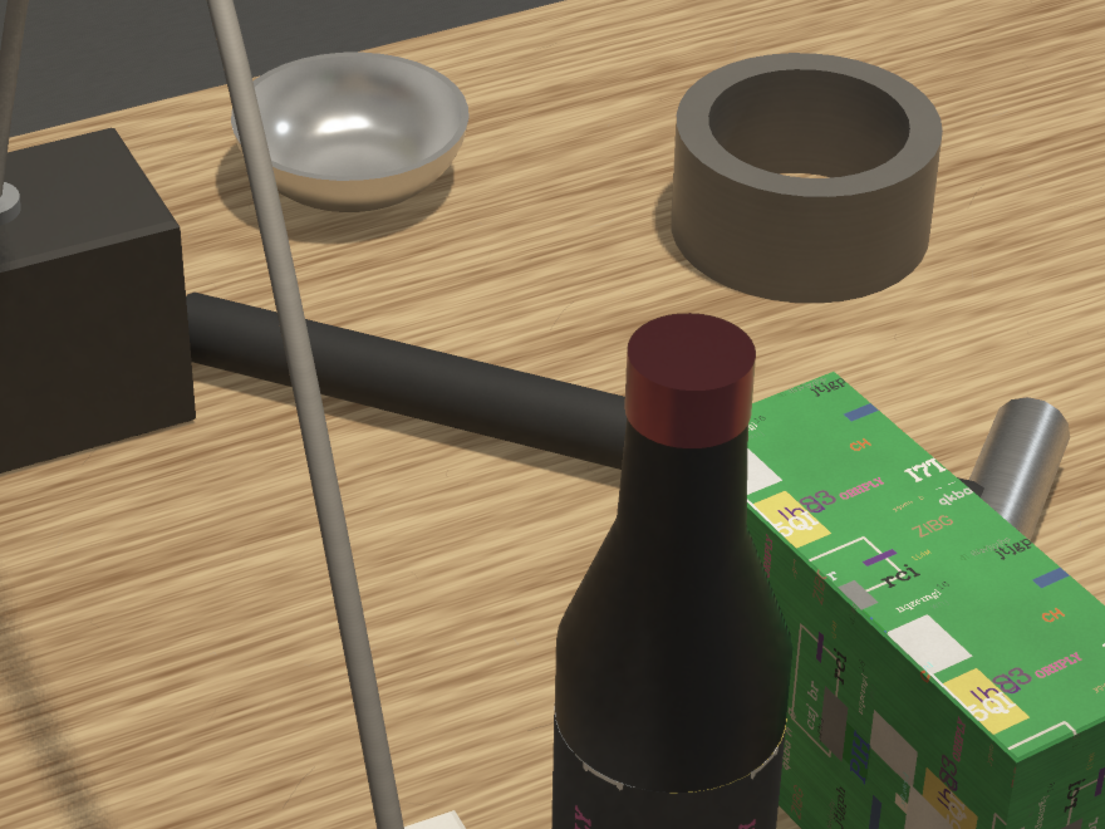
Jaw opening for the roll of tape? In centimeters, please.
About 9.7 centimetres across.
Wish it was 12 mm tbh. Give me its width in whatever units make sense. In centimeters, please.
About 9.7 centimetres.
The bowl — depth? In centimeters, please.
Maybe 114.6 centimetres.
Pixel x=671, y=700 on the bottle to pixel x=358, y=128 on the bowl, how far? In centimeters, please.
The distance is about 50.3 centimetres.
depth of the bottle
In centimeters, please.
Maybe 69.5 centimetres.
